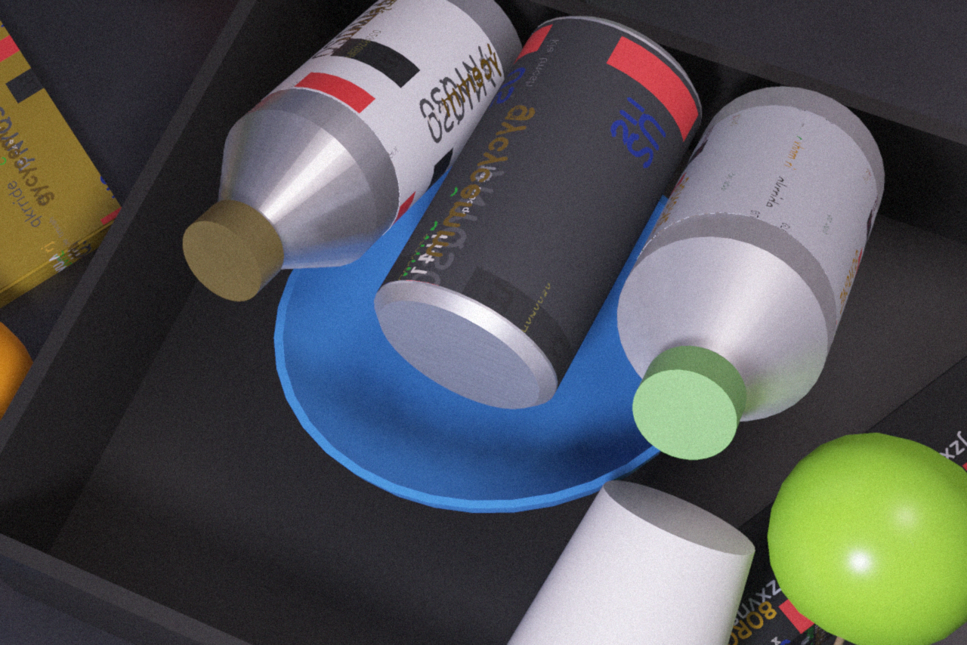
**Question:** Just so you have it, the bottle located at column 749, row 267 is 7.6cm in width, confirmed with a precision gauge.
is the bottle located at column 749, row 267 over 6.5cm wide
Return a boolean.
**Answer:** true

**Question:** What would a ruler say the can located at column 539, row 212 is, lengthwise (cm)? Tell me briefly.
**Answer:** 16.4cm.

